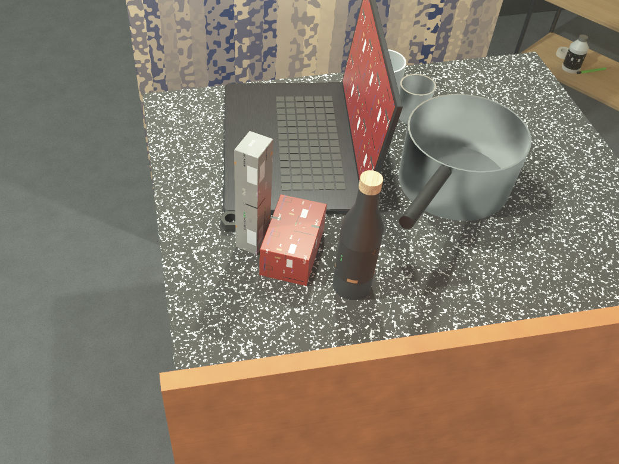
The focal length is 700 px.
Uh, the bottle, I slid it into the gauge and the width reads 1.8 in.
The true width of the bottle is 1.8 in.
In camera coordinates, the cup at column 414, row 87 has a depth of 41.8 in.
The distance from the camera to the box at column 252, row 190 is 32.1 in.
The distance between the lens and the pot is 40.5 in.
